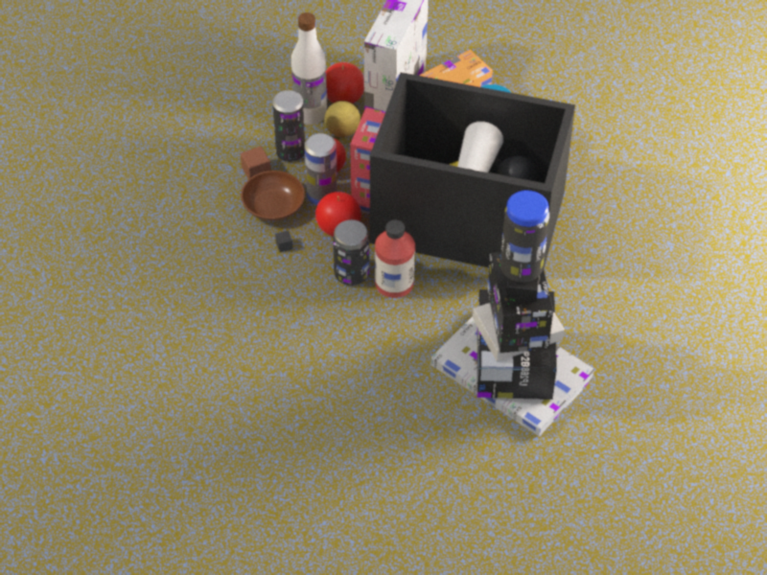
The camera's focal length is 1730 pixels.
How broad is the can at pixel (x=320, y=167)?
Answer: 0.05 meters
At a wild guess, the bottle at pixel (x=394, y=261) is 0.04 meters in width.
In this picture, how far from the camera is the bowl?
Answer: 3.03 meters
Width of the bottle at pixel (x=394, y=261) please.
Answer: 0.06 meters
